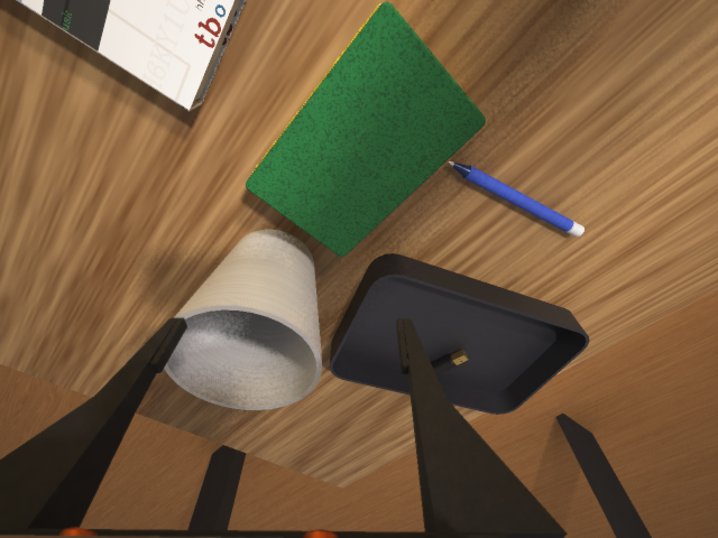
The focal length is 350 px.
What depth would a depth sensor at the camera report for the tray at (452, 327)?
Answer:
11.6 inches
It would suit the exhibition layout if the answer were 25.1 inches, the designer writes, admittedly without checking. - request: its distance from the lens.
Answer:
11.6 inches
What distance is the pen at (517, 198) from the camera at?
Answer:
8.7 inches
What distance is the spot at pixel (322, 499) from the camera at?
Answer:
88.5 inches
